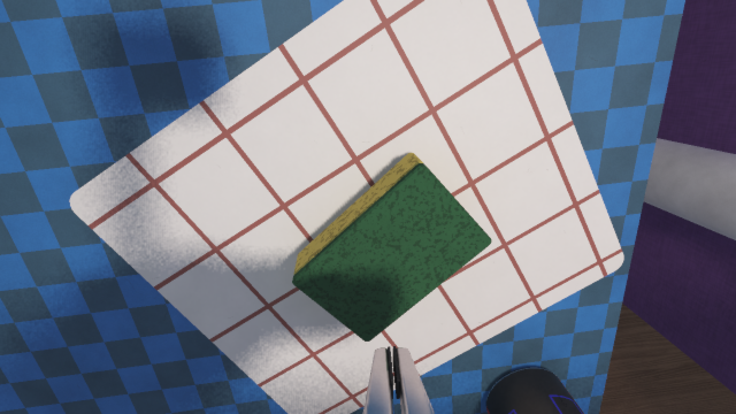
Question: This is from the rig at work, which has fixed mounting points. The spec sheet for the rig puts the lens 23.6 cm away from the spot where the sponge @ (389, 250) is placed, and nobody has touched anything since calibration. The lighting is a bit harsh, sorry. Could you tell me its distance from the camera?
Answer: 23.6 cm

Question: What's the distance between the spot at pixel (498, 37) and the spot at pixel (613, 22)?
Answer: Around 7.9 cm

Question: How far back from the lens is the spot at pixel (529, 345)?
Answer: Around 33.1 cm

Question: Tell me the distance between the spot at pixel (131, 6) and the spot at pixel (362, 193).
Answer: Around 18.2 cm

